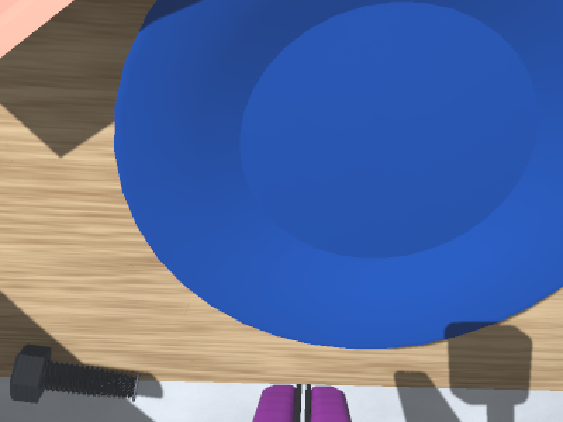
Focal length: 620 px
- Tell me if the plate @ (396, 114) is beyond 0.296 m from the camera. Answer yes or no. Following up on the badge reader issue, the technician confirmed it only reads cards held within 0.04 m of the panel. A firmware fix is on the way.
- No.
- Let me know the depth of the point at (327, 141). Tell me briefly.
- Relative to the camera, the point at (327, 141) sits at a depth of 0.246 m.
